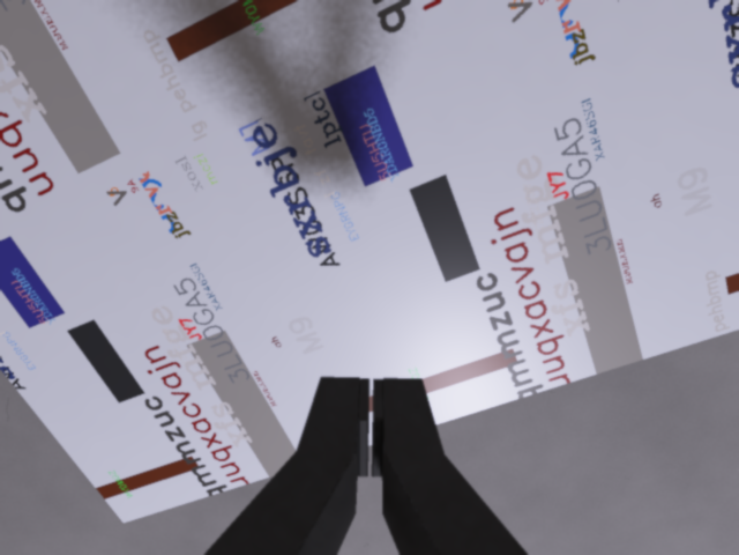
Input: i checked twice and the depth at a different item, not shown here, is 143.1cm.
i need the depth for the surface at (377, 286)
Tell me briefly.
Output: The surface at (377, 286) has a depth from the camera of 17.4cm.
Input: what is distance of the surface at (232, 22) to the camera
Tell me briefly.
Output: The z-distance from the camera to the surface at (232, 22) is 14.4cm.
